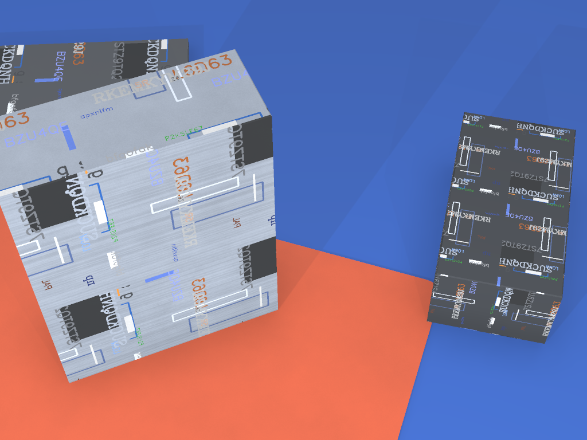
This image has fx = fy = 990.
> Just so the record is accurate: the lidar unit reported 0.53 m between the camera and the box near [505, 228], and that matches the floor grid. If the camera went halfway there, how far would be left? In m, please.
0.265 m
